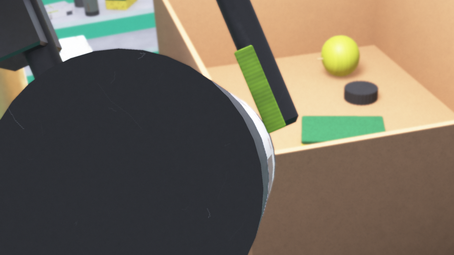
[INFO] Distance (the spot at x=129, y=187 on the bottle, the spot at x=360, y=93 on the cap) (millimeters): 929
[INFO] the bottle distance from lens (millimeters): 146
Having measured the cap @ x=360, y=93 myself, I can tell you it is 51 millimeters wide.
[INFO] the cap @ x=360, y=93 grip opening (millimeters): 51
